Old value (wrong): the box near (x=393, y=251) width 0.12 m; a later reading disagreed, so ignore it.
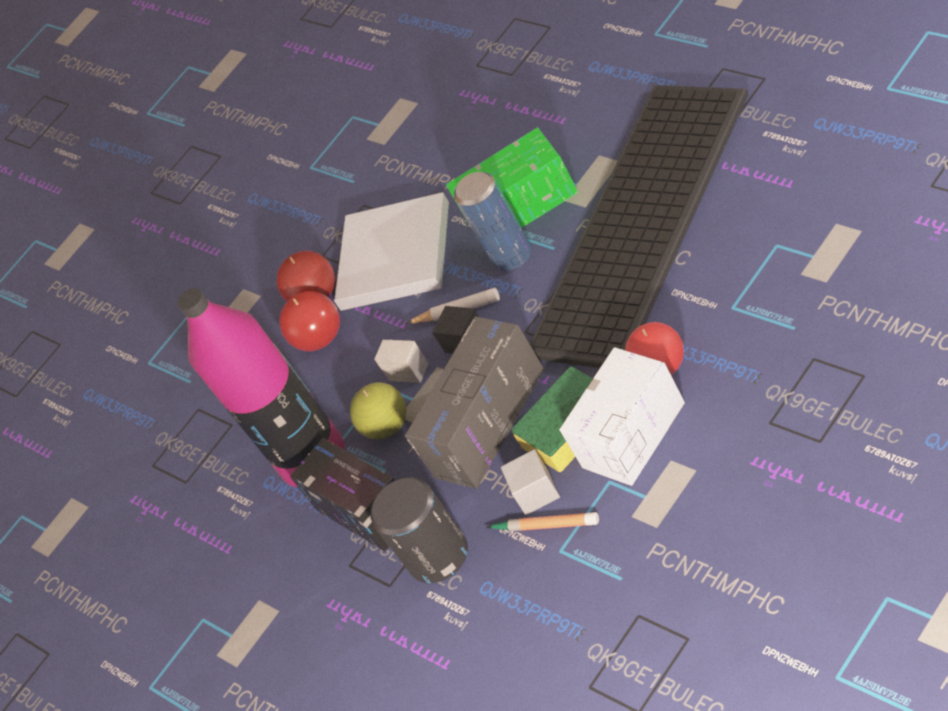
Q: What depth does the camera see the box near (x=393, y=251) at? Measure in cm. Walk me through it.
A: Real size ≈ 14.4 cm
Opposite edges: (340, 262), (445, 239)
Size in pixels = √((445 − 340)² + (262 − 239)²) = 107 px
Focal length ≈ 1960 px
Depth = focal length × real size ÷ size in pixels = 1960 × 14.4 ÷ 107 = 263.8 cm
